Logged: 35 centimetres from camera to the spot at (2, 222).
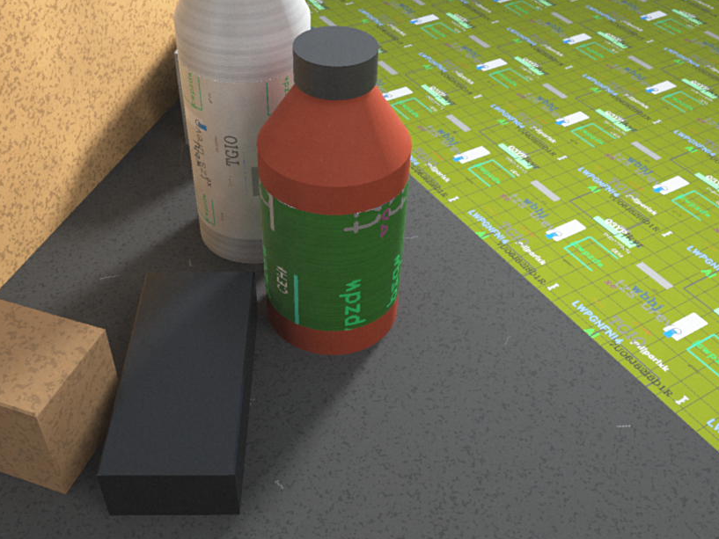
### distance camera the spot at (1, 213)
34.8 centimetres

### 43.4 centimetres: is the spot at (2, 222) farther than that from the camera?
No

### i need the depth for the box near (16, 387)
26.2 centimetres

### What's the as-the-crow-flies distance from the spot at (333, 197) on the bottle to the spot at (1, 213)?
16.1 centimetres

